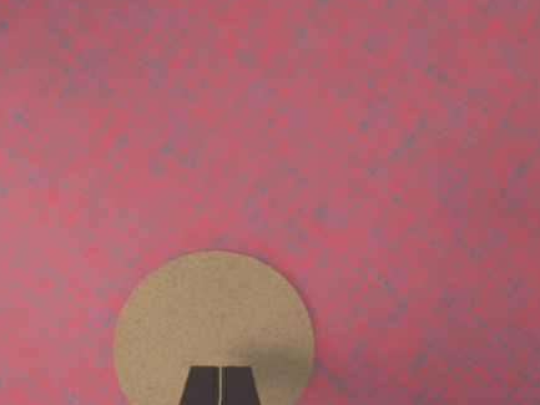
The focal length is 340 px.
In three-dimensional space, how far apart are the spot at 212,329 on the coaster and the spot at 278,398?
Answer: About 4.2 centimeters
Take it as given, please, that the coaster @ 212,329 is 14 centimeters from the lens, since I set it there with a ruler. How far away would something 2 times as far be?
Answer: 28 centimeters
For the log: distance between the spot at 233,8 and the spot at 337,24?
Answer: About 4.3 centimeters
